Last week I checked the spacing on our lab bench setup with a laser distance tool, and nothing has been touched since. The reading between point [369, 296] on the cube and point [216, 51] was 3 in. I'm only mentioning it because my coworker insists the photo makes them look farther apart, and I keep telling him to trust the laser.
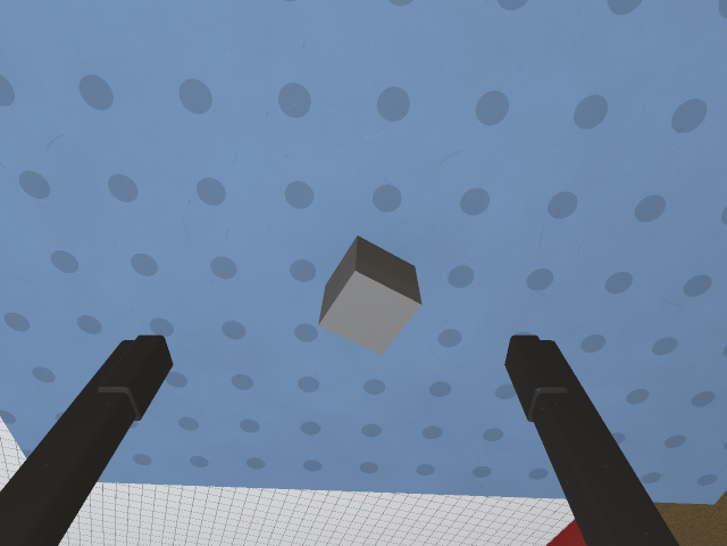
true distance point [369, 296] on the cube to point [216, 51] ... 3 in
